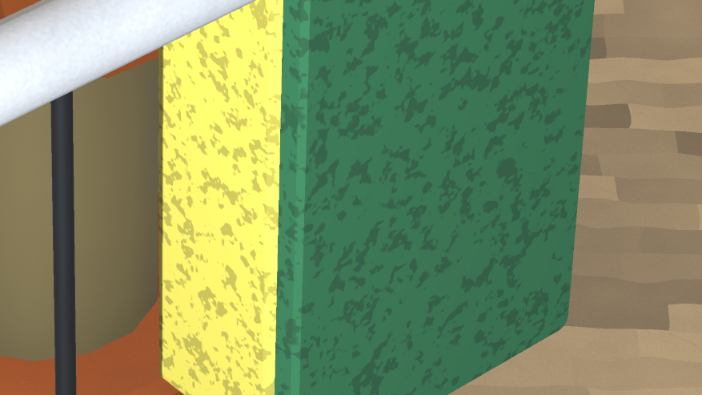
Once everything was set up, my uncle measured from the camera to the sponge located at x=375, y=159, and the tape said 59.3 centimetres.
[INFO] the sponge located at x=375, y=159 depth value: 59.3 centimetres
